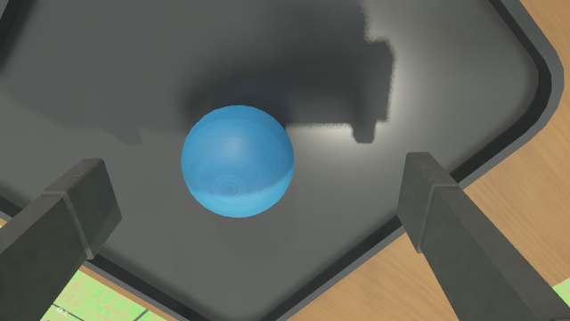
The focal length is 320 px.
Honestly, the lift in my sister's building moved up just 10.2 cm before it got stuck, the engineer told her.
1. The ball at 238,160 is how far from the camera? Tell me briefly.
10.1 cm or so.
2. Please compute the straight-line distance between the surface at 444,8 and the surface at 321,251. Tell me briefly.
My estimate is 12.3 cm.
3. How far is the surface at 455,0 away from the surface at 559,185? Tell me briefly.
roughly 10.4 cm
